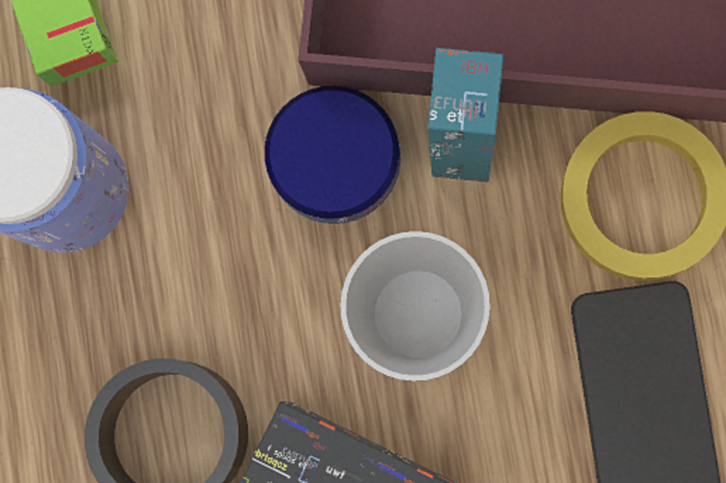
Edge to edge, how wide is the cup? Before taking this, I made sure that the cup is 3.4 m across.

About 3.4 in, going by the photo. Is 3.4 m a typo?

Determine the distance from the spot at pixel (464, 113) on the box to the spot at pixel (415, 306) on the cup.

7.9 in

